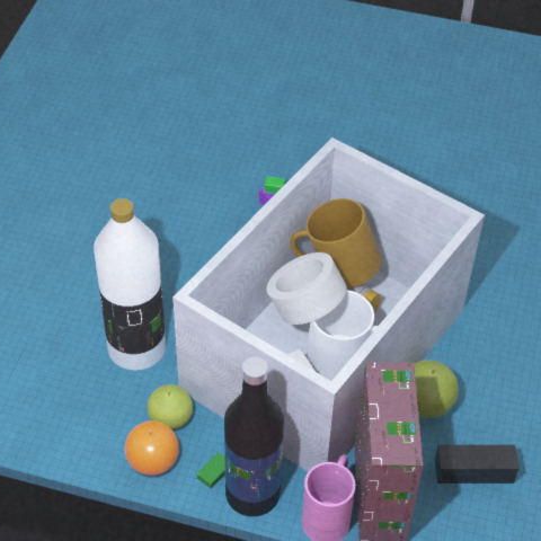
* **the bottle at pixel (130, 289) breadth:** 0.08 m
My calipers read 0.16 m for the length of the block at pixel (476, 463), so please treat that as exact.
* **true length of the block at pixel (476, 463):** 0.16 m
